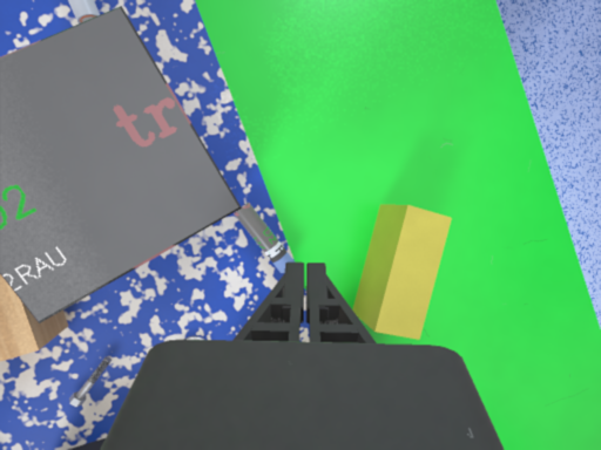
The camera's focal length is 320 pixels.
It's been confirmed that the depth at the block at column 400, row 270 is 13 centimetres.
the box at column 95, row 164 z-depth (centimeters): 7
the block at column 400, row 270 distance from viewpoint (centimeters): 13
